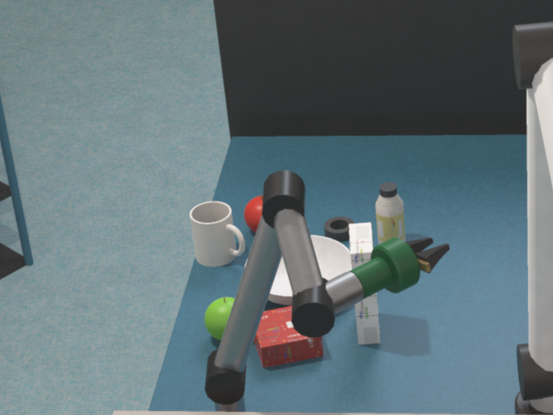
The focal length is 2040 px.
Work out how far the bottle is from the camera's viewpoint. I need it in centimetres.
Roughly 349cm.
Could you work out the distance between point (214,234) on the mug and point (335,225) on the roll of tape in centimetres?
About 23cm apart.
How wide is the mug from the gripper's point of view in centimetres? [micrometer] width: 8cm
8cm wide.
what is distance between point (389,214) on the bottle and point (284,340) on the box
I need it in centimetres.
It comes to 35cm.
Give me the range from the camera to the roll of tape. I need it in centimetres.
That's 356cm.
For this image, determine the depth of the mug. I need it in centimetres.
That's 346cm.
